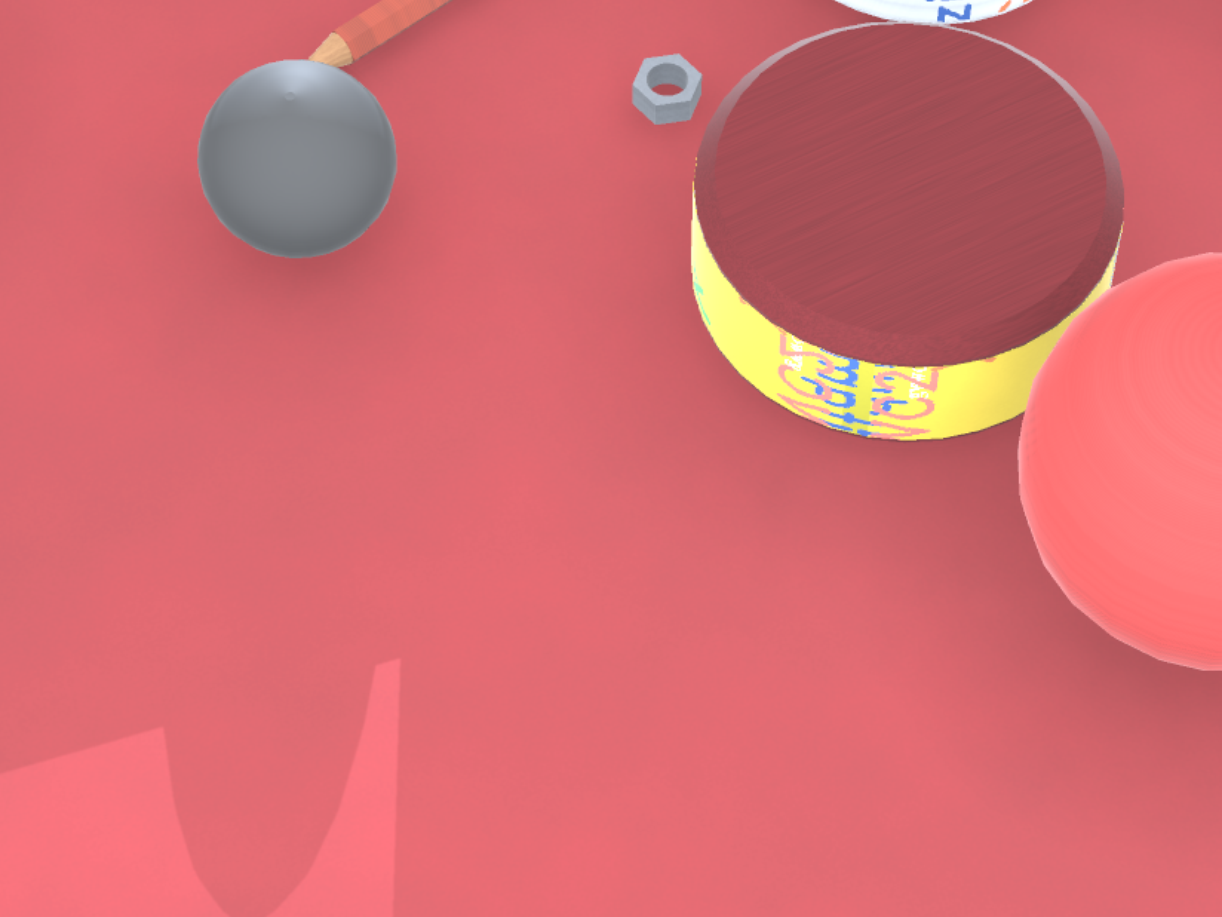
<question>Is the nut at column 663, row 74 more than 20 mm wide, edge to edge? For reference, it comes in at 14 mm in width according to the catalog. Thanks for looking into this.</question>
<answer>Nope</answer>
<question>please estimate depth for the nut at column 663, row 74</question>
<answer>754 mm</answer>
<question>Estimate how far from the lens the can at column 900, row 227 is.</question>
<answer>693 mm</answer>
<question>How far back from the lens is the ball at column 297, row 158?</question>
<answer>698 mm</answer>
